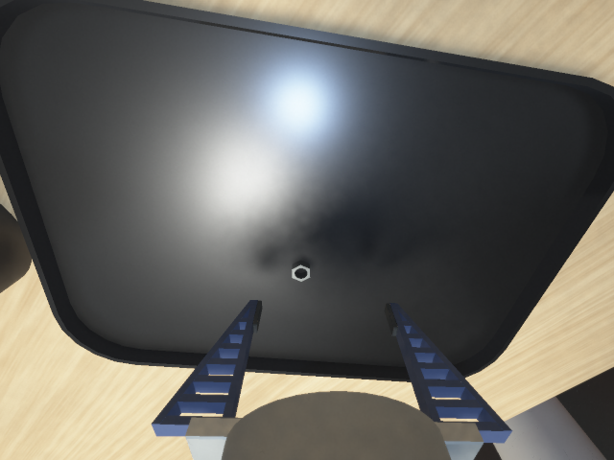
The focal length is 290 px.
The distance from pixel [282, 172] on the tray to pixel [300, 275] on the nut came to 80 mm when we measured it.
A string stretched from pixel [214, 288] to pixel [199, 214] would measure 65 mm.
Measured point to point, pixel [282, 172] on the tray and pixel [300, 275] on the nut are 80 mm apart.
